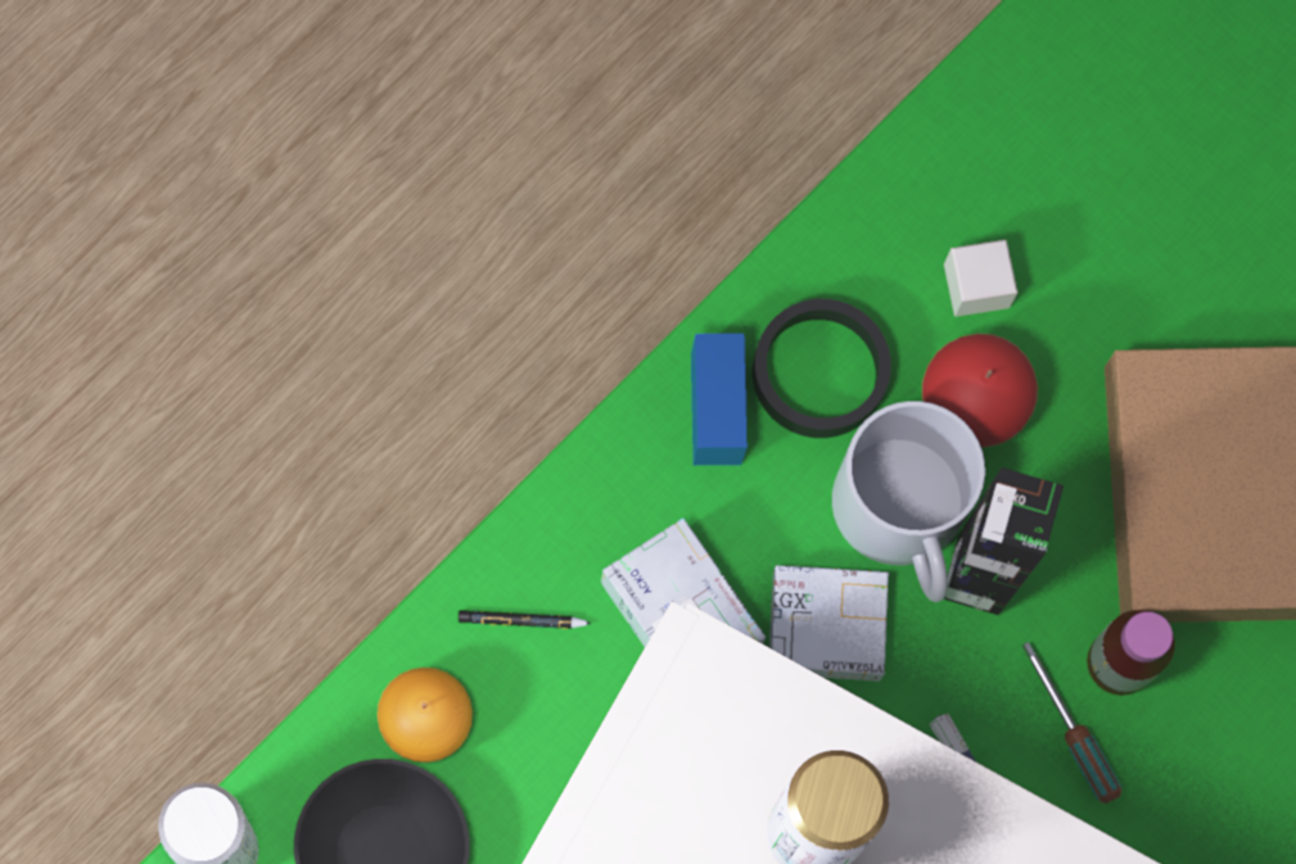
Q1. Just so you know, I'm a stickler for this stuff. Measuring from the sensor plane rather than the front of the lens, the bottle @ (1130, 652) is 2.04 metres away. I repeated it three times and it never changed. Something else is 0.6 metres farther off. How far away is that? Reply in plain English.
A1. Going by the figure you gave, it's 2.64 metres.

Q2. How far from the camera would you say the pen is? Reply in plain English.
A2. Seen from the camera, the pen lies at a depth of 2.13 metres.

